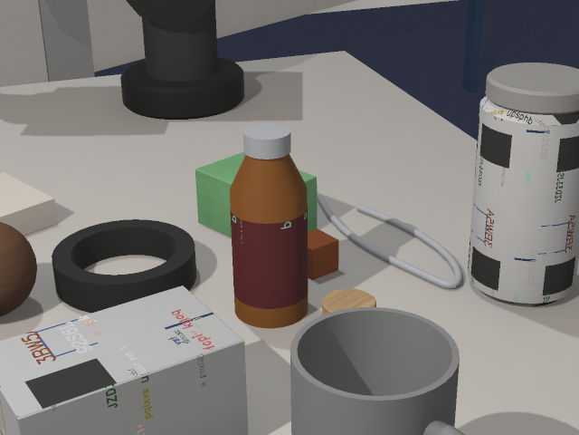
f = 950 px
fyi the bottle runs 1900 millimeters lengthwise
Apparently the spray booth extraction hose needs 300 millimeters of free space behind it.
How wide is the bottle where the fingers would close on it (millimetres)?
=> 49 millimeters
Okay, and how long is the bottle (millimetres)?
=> That 1900 millimeters doesn't fit this picture. I'd estimate 135 millimeters.
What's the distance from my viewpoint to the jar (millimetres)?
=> 611 millimeters
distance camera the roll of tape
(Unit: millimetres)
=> 727 millimeters
